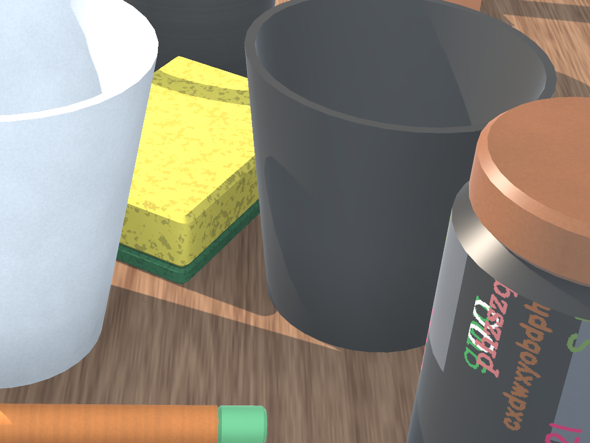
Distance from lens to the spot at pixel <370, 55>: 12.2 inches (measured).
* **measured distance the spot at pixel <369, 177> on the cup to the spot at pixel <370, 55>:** 2.4 inches
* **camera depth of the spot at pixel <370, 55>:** 12.2 inches
